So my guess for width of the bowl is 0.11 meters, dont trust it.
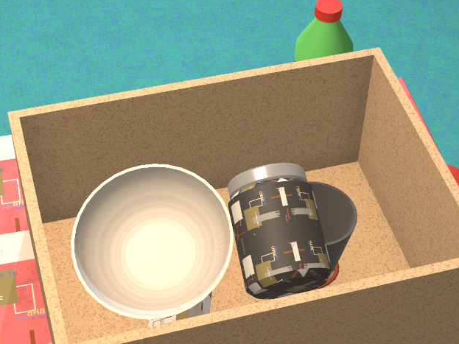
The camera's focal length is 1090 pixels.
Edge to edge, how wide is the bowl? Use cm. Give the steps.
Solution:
Depth ≈ 103.0 cm
Opposite edges: (95, 299), (209, 184)
Apparent size = √((209 - 95)² + (299 - 184)²) = 162 px
Real size = depth × apparent size / focal length = 103.0 × 162 / 1090 = 15.3 cm
